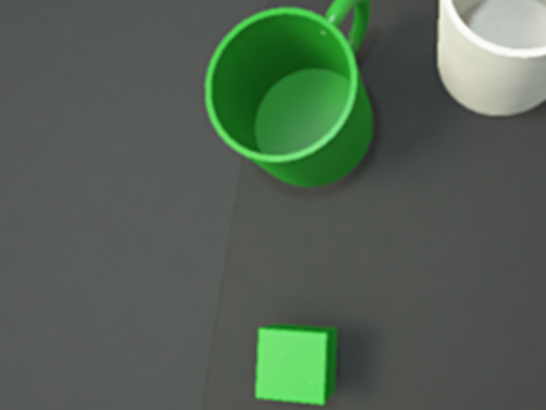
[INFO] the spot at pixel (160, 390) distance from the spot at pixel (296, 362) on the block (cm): 94.1
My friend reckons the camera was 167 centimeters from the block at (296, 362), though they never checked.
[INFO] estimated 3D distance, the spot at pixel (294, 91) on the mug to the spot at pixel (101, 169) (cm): 97.6
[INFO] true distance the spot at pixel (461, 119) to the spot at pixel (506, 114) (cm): 2.9
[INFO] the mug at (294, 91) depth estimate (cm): 43.3
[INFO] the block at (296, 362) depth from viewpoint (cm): 36.8
